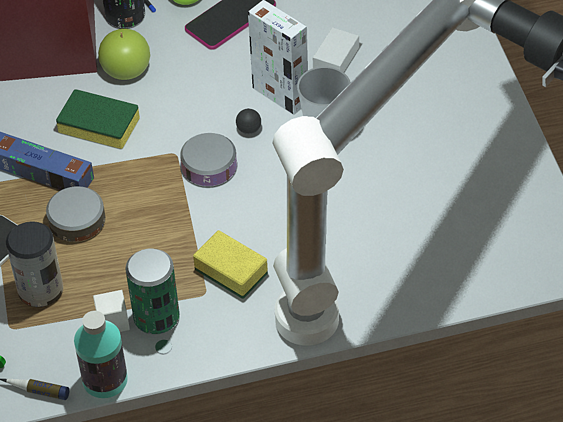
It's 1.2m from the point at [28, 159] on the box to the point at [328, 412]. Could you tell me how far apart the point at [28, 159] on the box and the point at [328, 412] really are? I get 1.2m.
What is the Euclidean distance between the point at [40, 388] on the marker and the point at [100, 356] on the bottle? It comes to 0.16m.
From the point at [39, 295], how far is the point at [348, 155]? It comes to 0.69m.
